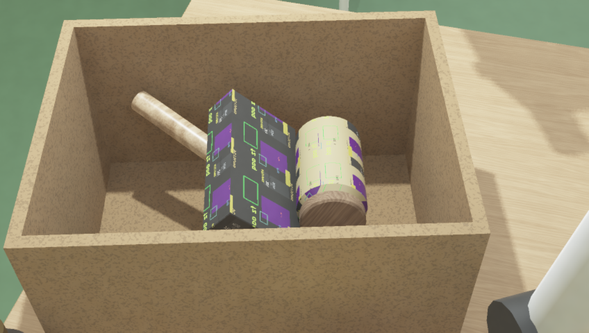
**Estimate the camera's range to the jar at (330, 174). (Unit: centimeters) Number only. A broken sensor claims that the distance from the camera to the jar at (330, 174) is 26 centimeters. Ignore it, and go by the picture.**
75

